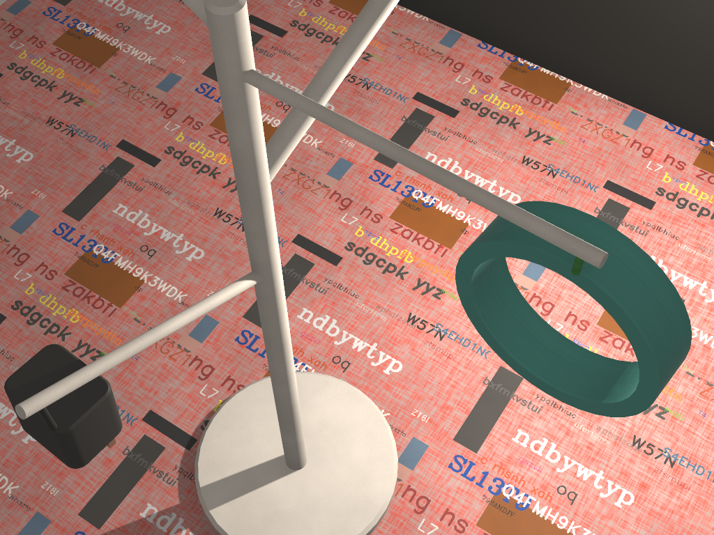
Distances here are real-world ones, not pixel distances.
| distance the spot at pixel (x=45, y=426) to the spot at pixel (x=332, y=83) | 20 centimeters. |
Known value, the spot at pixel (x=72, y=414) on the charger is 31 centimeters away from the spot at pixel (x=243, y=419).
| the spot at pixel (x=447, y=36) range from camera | 96 centimeters. |
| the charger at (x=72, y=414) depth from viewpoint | 42 centimeters. |
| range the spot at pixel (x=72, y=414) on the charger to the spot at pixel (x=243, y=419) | 31 centimeters. |
